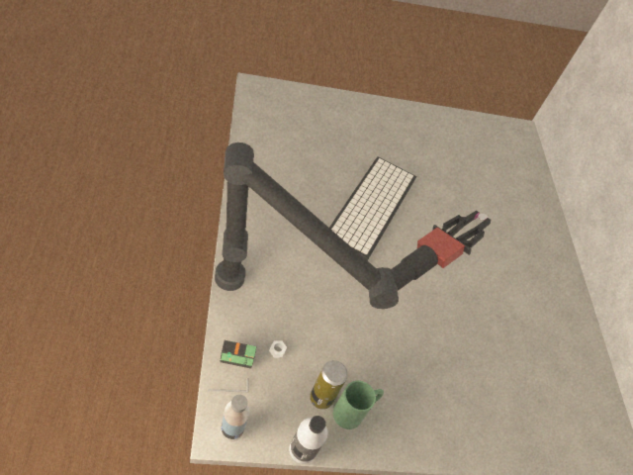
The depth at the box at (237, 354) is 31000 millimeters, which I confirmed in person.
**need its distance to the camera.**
Roughly 1287 millimeters. The 31000 millimeters figure must have the wrong number or unit.

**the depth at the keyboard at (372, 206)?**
About 1667 millimeters.

